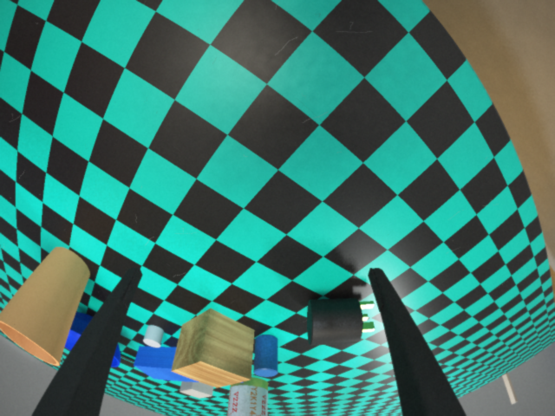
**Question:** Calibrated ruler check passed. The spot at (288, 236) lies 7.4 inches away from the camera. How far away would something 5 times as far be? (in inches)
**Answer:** 37 inches

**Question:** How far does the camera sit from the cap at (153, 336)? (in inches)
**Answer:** 10.3 inches

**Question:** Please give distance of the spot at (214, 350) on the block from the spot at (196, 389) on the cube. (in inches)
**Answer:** 7.2 inches

